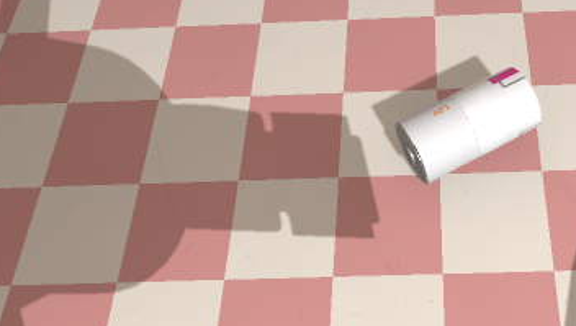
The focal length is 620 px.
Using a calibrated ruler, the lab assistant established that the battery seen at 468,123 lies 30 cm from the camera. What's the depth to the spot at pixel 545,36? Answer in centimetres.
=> 35.2
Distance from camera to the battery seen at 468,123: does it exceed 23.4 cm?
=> yes
